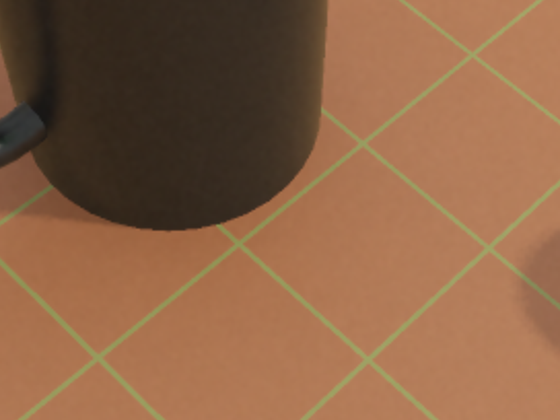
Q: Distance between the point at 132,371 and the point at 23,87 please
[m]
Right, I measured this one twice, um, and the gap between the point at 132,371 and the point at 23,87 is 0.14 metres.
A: According to the information above, 0.14 metres.
